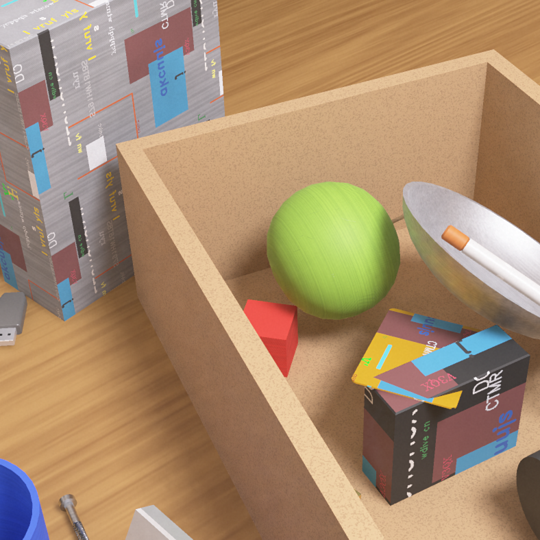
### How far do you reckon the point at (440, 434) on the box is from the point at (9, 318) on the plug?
Somewhere around 0.293 m.

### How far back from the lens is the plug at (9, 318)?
Approximately 0.704 m.

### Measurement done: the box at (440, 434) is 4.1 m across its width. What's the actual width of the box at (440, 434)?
4.1 m can't be right. It looks like about 0.096 m.

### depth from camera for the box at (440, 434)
0.568 m from the camera.

